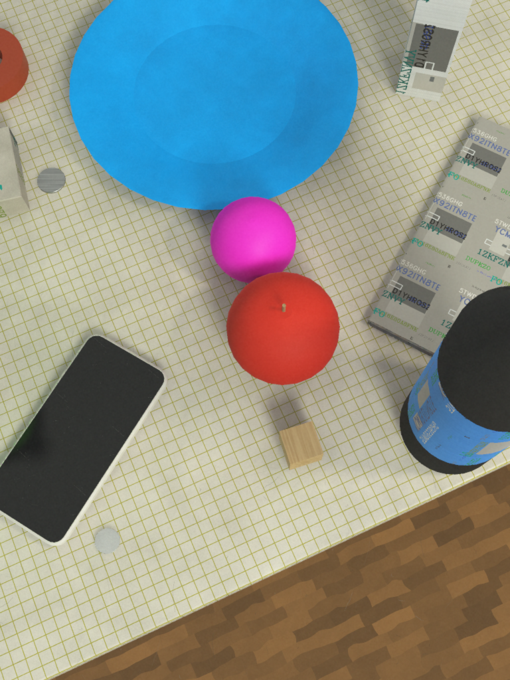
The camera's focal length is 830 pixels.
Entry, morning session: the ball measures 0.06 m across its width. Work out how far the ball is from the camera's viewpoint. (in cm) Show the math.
Actual size: about 6.0 cm (given)
Opposite edges: (211, 252), (293, 224)
Apparent size = sqrt((293 - 211)^2 + (252 - 224)^2) = 87 px
Distance from the camera = focal length * actual size / apparent size = 830 * 6.0 / 87 = 57.2 cm
